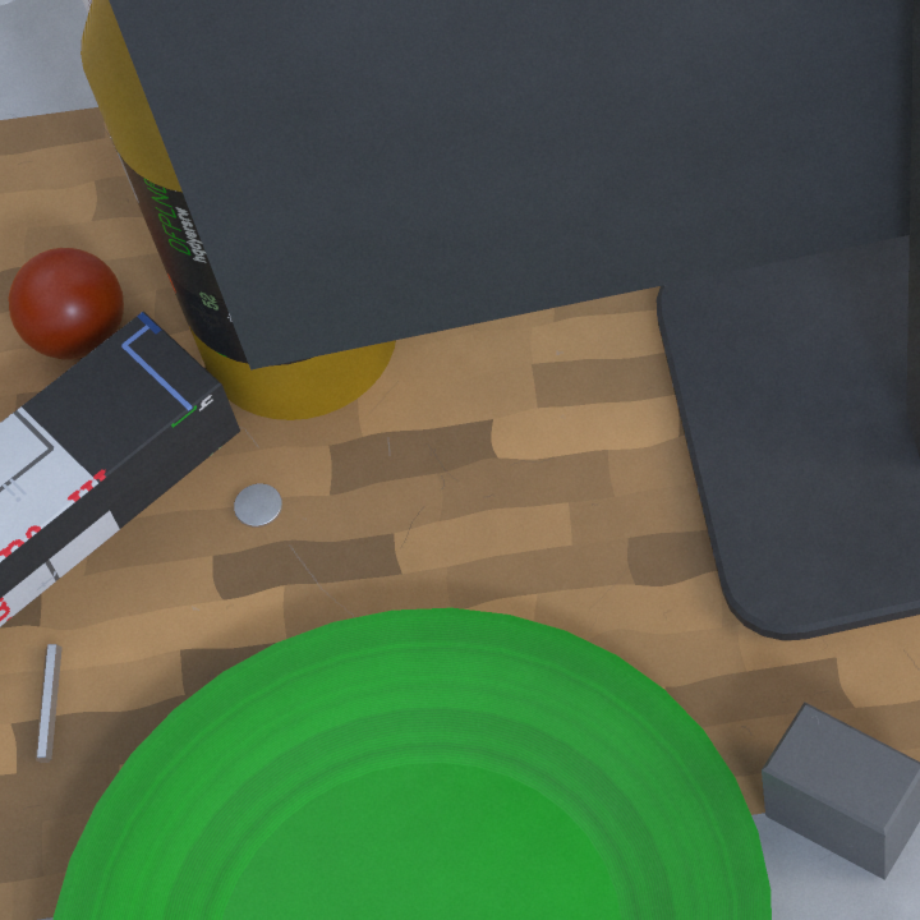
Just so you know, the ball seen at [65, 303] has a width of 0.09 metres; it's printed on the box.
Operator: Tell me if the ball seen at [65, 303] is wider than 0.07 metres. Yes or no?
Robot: Yes
